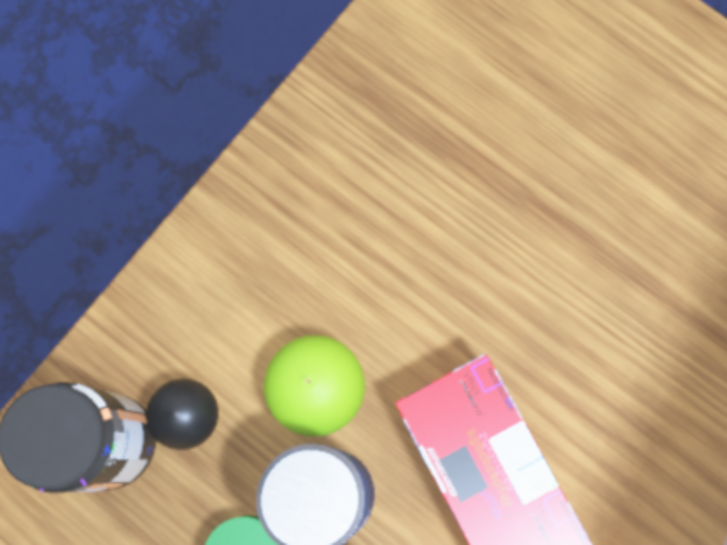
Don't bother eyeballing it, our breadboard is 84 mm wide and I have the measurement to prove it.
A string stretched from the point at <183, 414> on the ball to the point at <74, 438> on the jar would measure 93 mm.
